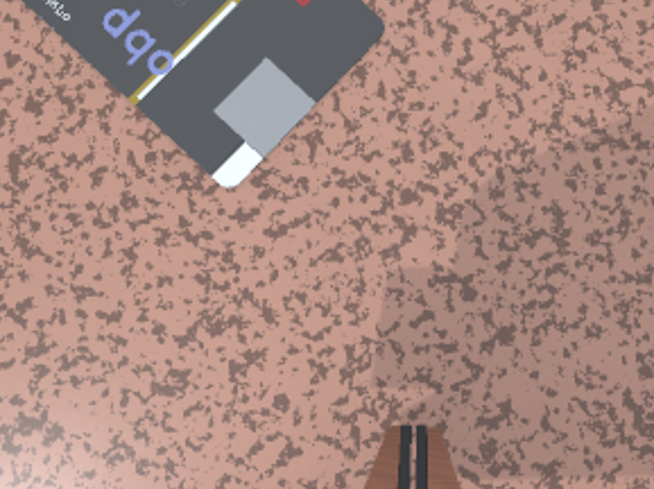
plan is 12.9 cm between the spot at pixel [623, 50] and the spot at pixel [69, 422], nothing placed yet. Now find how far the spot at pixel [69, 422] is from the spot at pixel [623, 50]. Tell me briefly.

roughly 15.3 cm

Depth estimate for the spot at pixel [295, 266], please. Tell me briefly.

Around 16.9 cm.

